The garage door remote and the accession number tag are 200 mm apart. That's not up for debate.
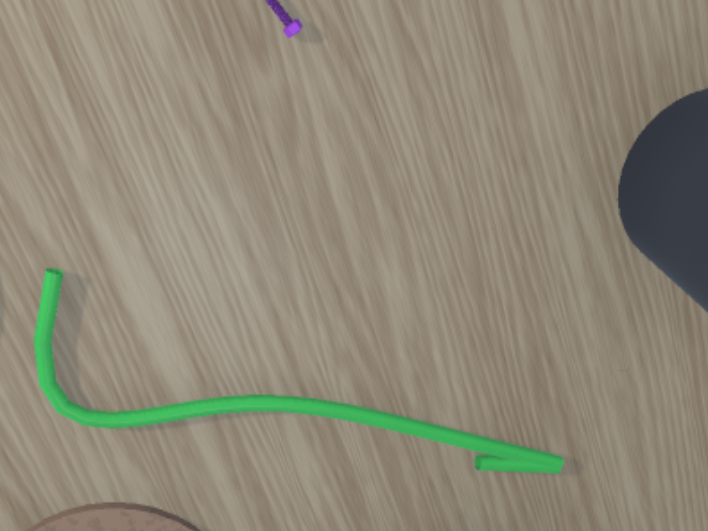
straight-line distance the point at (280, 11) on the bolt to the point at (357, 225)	70 mm
